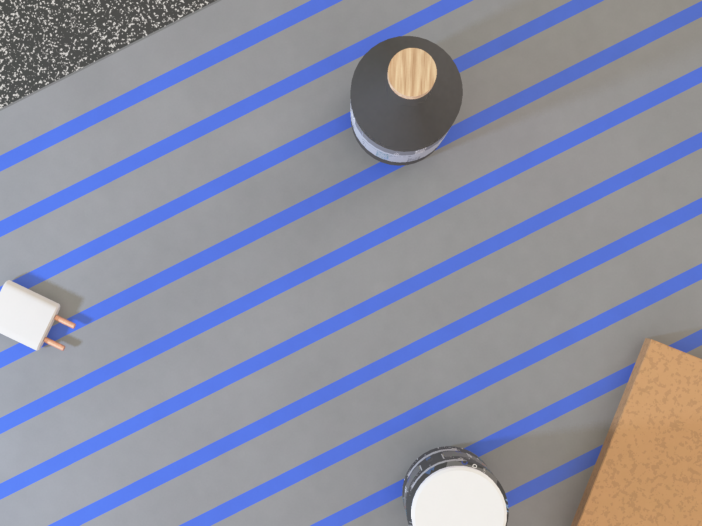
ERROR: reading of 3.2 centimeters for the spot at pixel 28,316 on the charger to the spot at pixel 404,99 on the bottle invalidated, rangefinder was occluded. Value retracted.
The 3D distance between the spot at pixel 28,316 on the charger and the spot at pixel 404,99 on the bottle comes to 40.7 centimeters.
